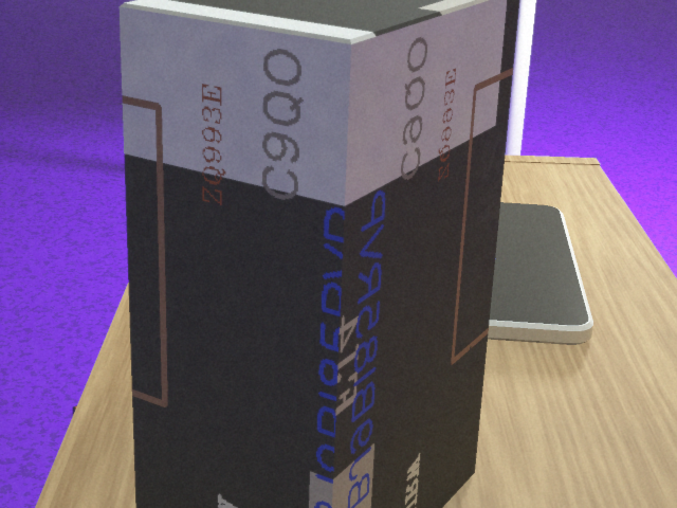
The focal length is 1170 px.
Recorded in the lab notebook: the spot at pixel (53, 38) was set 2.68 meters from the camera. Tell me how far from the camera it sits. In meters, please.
2.68

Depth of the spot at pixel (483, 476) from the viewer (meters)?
0.36

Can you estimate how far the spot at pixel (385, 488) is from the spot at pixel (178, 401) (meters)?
0.06

